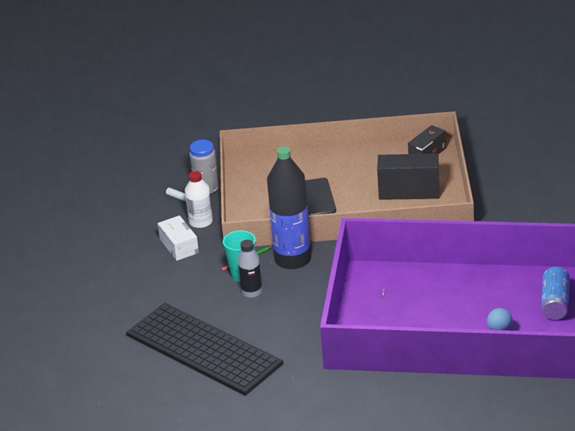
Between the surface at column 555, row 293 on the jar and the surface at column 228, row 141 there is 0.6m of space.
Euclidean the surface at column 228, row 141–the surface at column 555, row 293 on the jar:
0.6m
